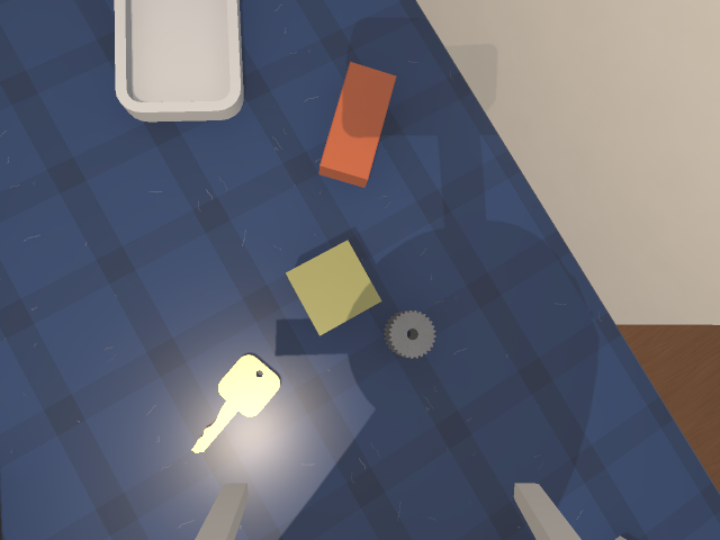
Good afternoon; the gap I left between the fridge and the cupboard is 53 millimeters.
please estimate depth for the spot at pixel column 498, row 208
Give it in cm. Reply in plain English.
Depth: 27.2cm.
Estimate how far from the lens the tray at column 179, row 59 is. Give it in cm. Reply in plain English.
About 25.7cm.
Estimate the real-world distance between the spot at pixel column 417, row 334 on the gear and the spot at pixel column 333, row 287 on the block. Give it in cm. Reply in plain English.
It comes to 5.6cm.
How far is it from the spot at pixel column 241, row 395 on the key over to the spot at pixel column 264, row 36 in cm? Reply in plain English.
Straight line: 21.5cm.
